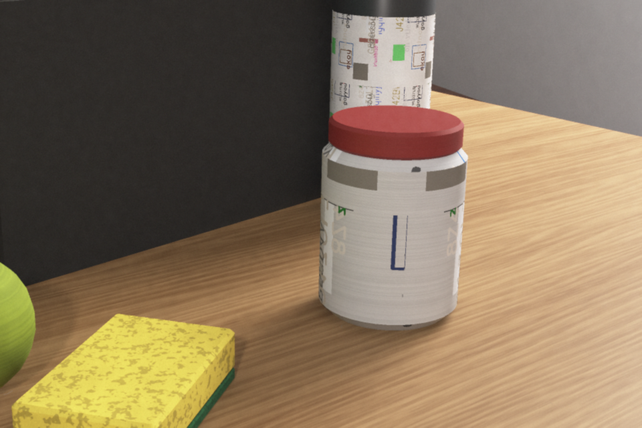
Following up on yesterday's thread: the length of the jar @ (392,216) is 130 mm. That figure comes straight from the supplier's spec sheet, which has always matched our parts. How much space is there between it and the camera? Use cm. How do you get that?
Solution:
Actual size ≈ 13.0 cm (given)
Endpoints: (390, 330), (396, 106)
Size in pixels = √((396 - 390)² + (330 - 106)²) = 224 px
Focal length ≈ 990 px
Depth = focal length × actual size / size in pixels = 990 × 13.0 / 224 = 57.5 cm
